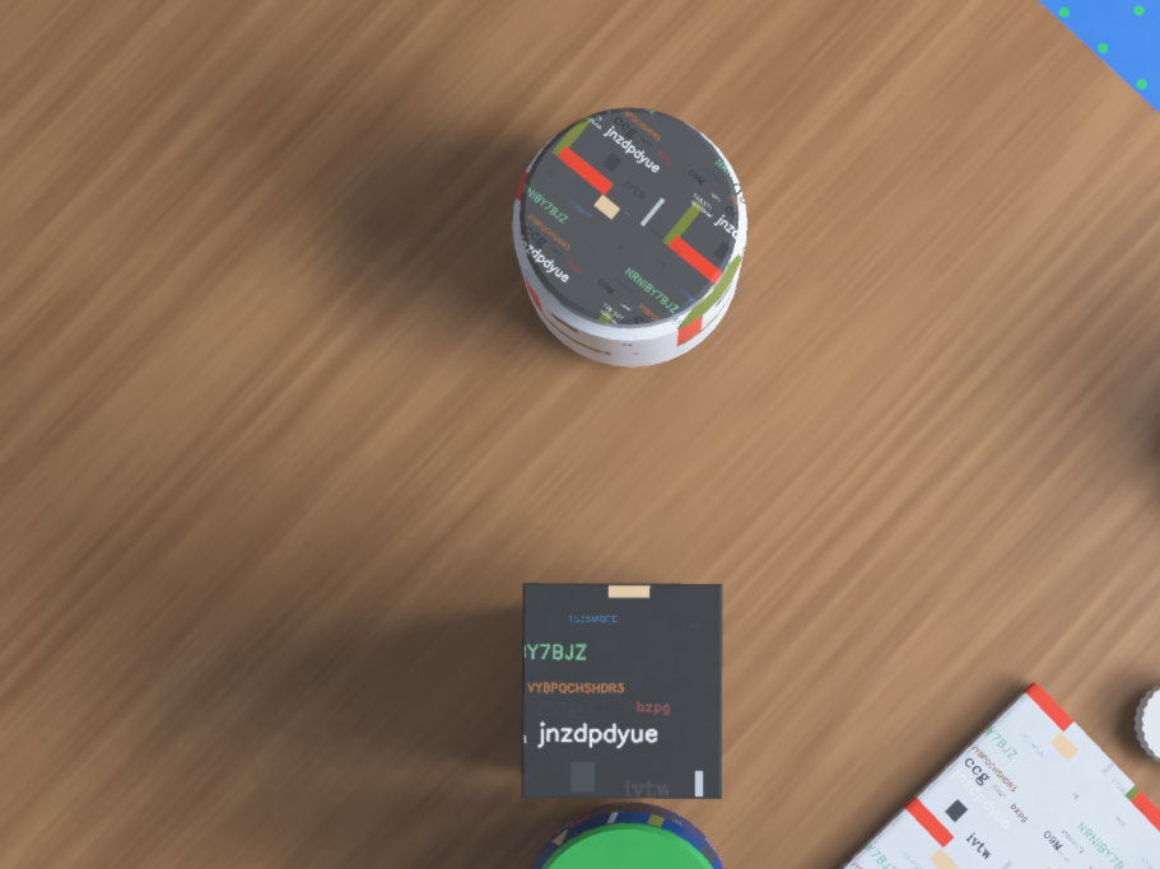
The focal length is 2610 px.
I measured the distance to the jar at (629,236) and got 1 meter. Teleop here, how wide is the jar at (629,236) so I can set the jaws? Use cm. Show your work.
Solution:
Depth ≈ 100.0 cm (as stated)
Endpoints: (520, 268), (743, 204)
Span in pixels = √((743 - 520)² + (268 - 204)²) = 232 px
Physical span = depth × span in pixels / focal length = 100.0 × 232 / 2610 = 8.9 cm
